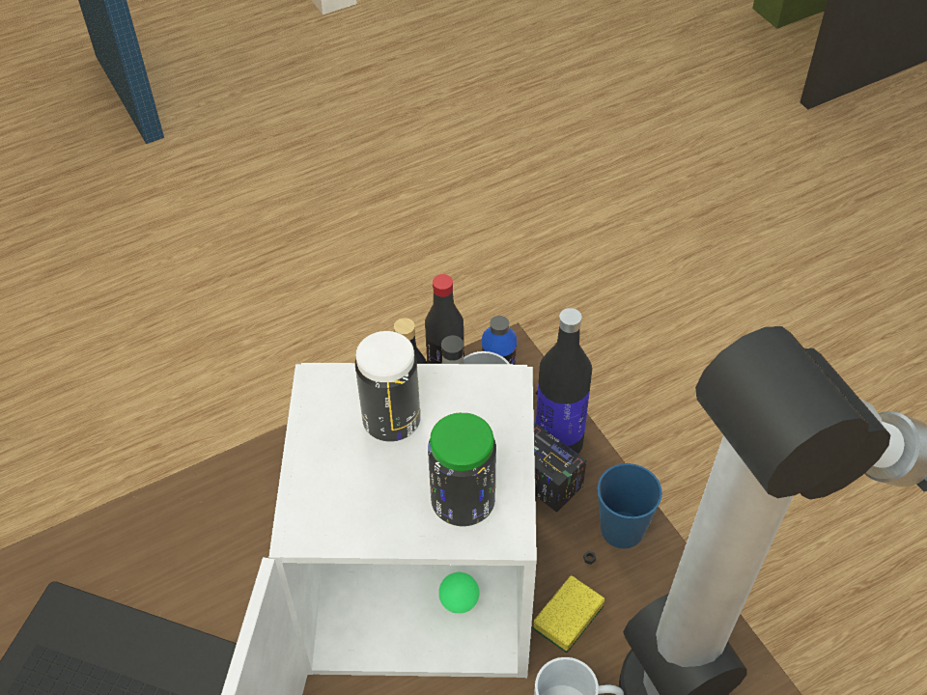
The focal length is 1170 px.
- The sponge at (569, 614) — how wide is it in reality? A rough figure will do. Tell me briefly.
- The true width of the sponge at (569, 614) is 6 cm.
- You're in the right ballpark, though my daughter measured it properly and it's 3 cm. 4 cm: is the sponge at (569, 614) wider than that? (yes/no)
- No
